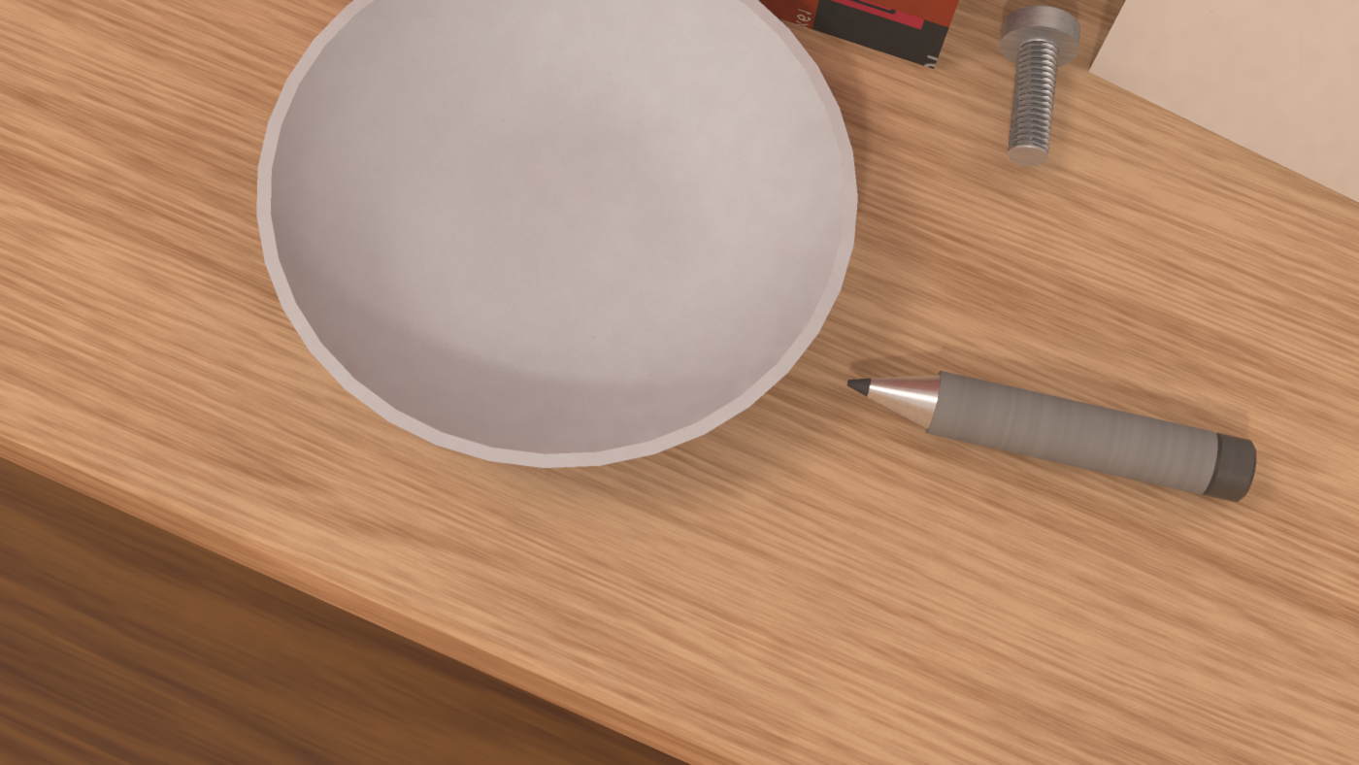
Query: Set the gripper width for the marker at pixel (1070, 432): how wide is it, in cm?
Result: ~1.4 cm
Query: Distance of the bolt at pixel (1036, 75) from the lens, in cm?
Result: ~42.8 cm
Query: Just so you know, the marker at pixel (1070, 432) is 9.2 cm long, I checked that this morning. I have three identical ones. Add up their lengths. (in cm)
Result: 27.6 cm
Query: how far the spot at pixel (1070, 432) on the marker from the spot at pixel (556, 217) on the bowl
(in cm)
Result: ~12.8 cm
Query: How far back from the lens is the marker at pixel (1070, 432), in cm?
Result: ~39.5 cm
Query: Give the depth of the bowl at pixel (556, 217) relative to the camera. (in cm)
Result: ~41.8 cm
